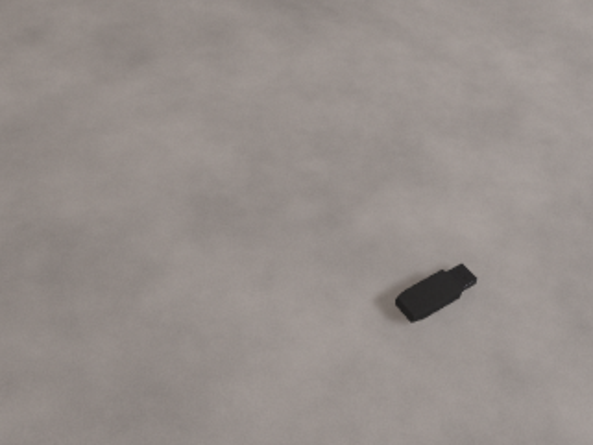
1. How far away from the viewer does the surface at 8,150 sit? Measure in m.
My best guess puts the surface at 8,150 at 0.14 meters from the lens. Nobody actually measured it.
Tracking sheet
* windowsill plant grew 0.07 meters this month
0.38 meters
